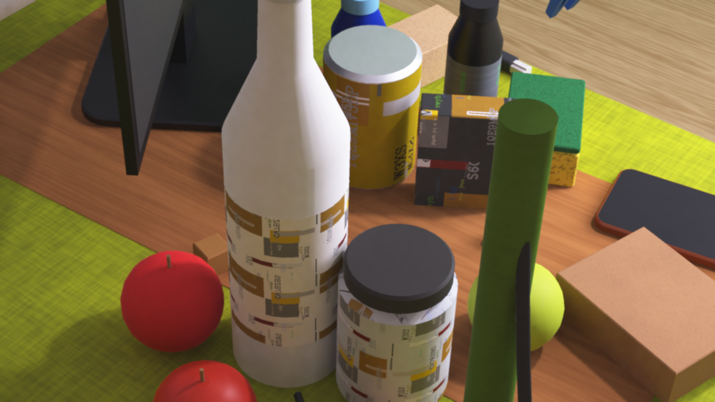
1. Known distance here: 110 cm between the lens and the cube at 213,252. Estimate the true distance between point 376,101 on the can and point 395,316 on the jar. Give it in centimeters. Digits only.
26.5
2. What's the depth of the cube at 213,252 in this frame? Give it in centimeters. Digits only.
110
